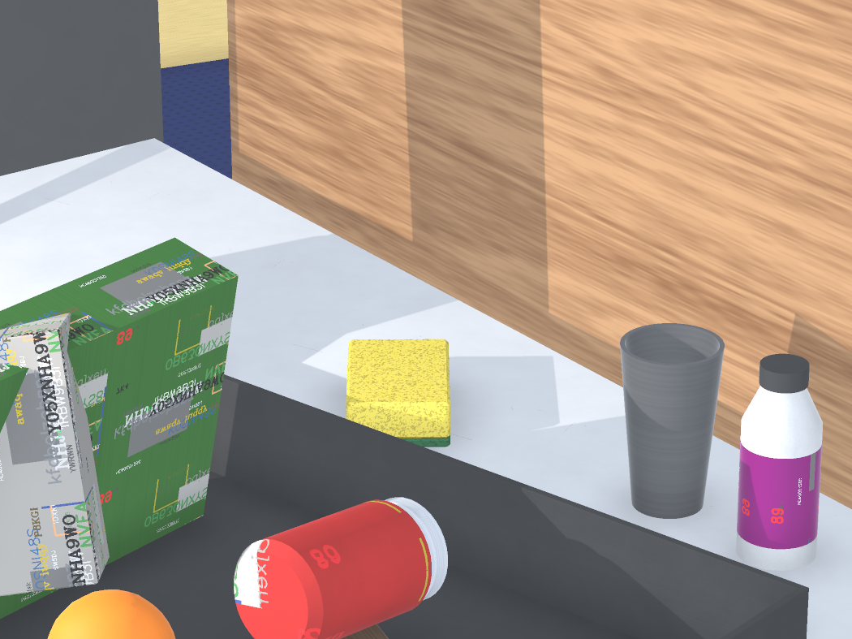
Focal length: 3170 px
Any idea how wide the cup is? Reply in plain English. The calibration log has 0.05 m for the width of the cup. 0.05 m wide.
